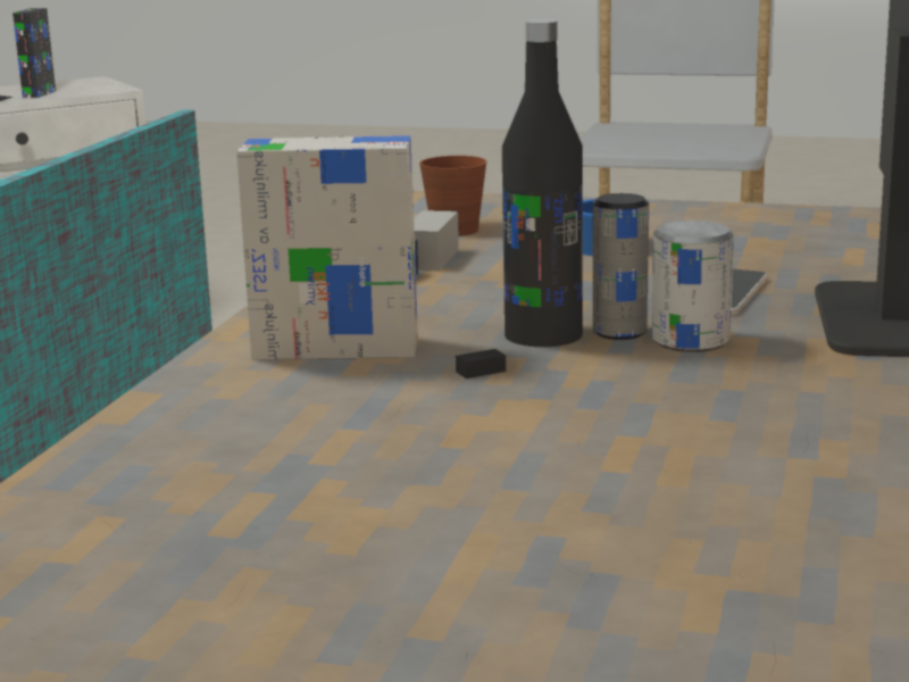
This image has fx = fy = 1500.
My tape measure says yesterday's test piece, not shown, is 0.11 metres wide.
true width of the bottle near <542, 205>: 0.07 metres
